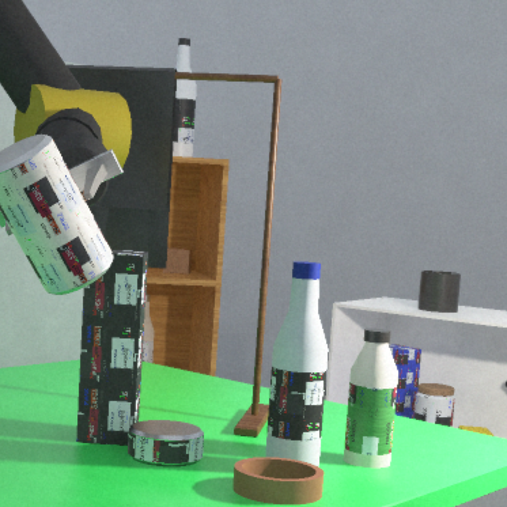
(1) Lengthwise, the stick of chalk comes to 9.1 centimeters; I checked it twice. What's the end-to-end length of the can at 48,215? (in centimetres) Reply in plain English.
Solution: around 13.1 centimeters
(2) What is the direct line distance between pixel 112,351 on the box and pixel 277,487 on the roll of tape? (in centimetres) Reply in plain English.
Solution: Around 28.5 centimeters.
